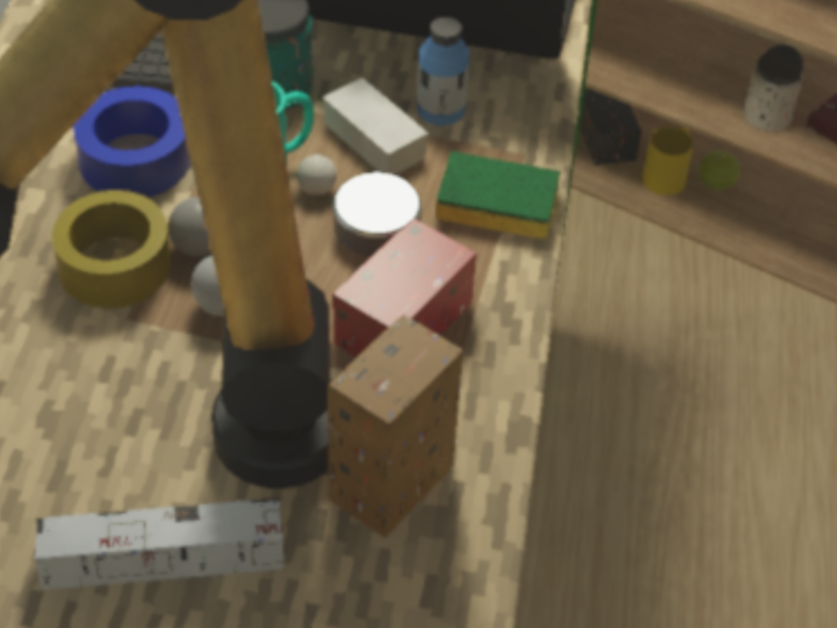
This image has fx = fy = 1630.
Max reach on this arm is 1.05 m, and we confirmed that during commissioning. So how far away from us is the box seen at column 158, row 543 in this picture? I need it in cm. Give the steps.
Real size ≈ 5.4 cm
Opposite edges: (156, 510), (161, 577)
Size in the image = sqrt((161 - 156)^2 + (577 - 510)^2) = 67 px
Depth = focal length * real size / size in the image = 1630 * 5.4 / 67 = 131.4 cm
